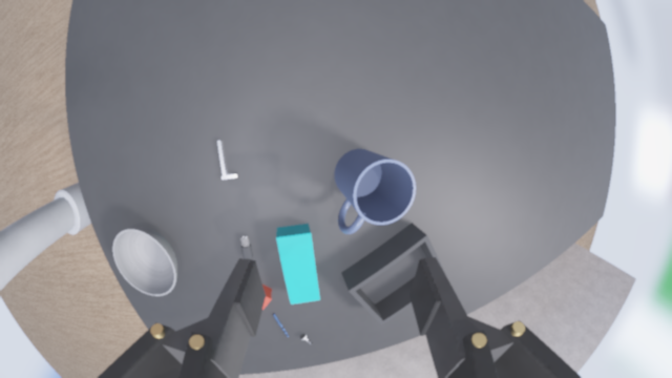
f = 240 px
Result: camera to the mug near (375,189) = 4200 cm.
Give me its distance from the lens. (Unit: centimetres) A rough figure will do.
It looks closer to 37 cm, so I'd double-check that 4200 cm.

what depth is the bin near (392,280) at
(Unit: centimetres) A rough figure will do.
43 cm.

